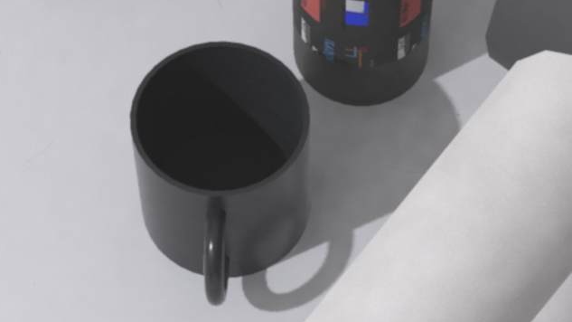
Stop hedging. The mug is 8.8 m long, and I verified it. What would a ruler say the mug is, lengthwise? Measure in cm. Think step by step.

8.8 m can't be right, so I'll go by the picture.
Depth ≈ 122.8 cm
Edges: (208, 41), (242, 276)
Size in pixels = √((242 - 208)² + (276 - 41)²) = 237 px
Focal length ≈ 2340 px
True size = depth × size in pixels / focal length = 122.8 × 237 / 2340 = 12.4 cm
